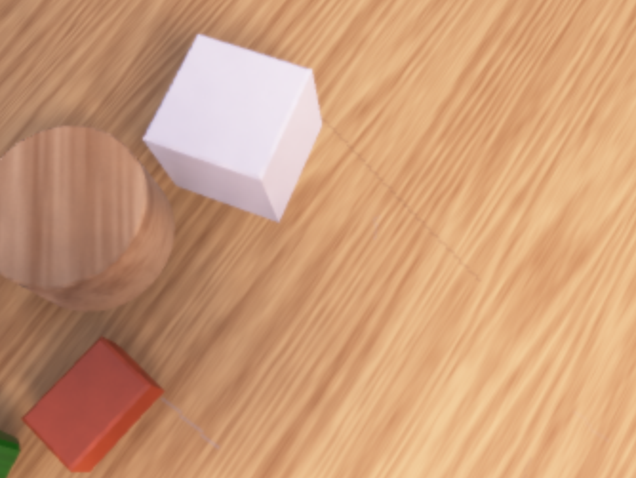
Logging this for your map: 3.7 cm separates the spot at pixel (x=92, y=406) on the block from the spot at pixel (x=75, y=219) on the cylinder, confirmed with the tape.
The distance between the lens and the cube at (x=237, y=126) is 14.7 cm.
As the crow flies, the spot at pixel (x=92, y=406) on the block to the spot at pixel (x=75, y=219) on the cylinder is 3.7 cm.
